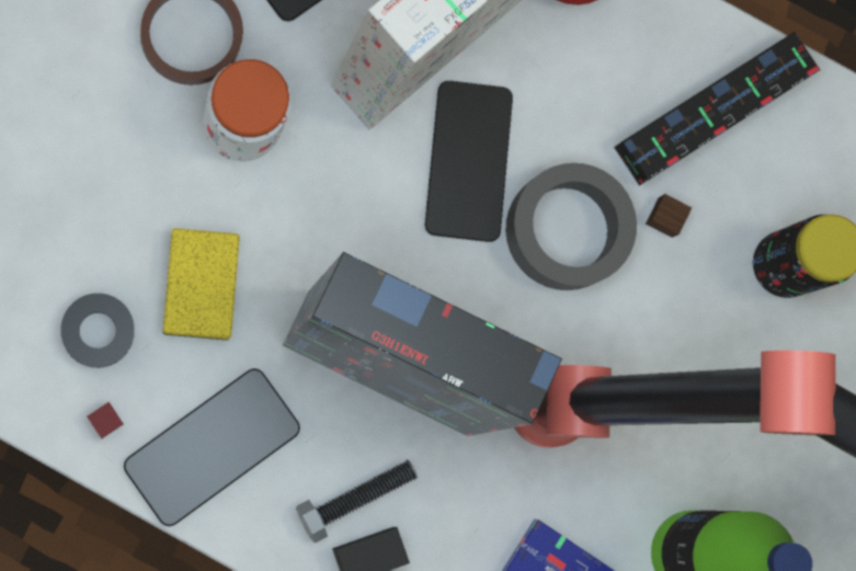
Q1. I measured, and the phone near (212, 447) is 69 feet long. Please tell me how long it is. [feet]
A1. It looks closer to 0.5 feet, so I'd double-check that 69 feet.

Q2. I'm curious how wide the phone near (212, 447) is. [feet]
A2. 0.2 feet.

